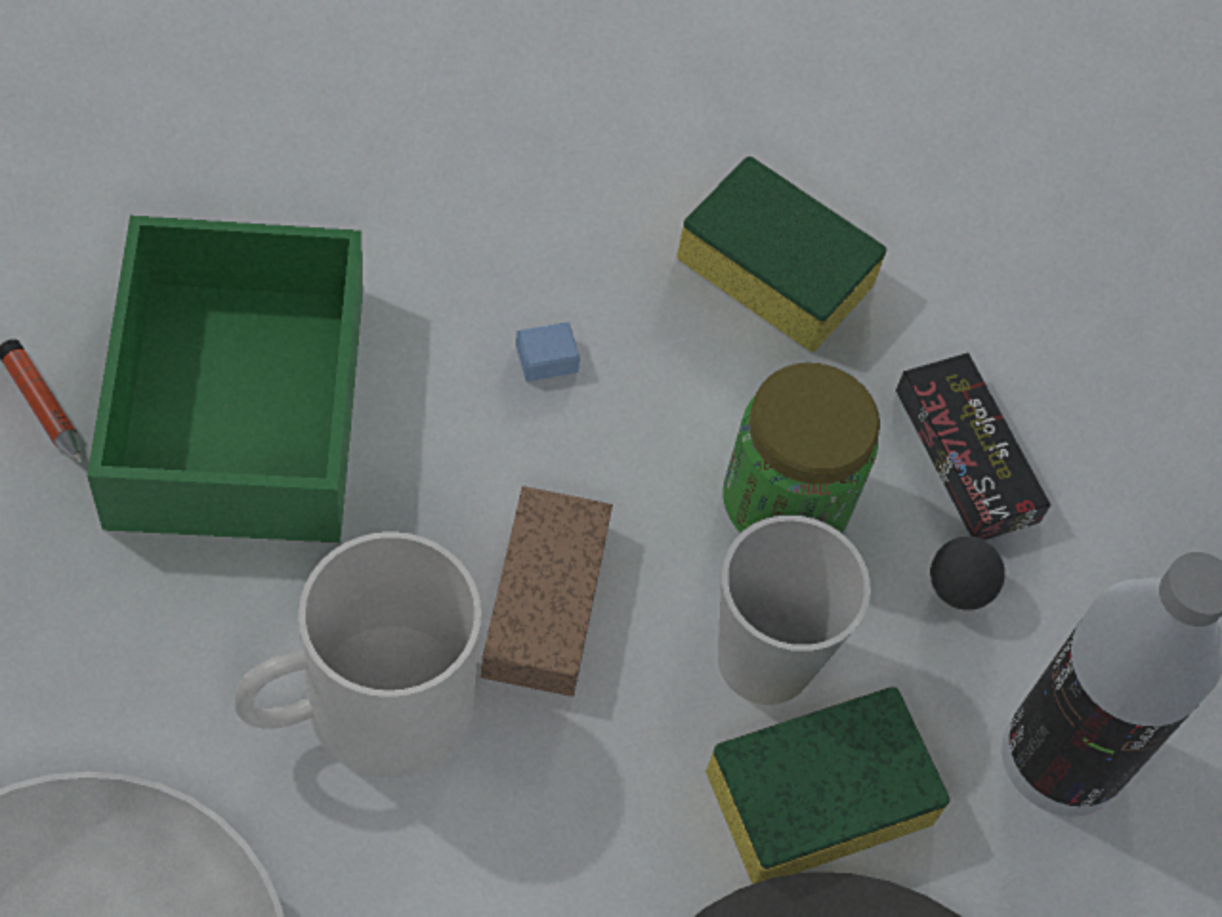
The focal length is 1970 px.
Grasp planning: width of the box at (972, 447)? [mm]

~47 mm.

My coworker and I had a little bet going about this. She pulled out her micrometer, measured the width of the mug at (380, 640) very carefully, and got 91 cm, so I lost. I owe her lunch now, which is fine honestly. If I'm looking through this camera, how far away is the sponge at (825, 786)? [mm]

~977 mm.

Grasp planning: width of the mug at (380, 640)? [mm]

Roughly 91 mm. The 91 cm figure must have the wrong number or unit.

